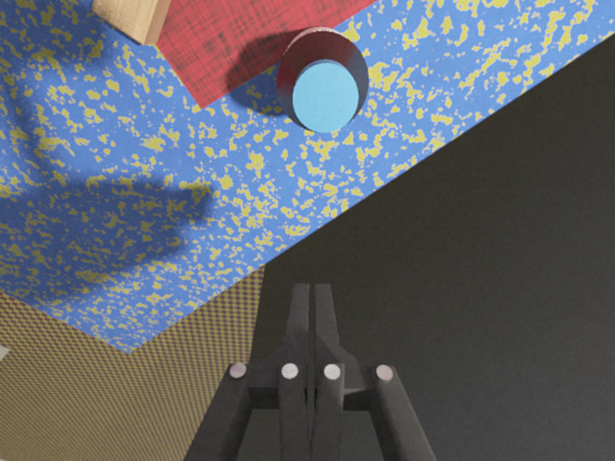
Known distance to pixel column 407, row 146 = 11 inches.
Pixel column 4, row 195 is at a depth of 12 inches.
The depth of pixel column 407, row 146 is 11 inches.
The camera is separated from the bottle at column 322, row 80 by 6 inches.
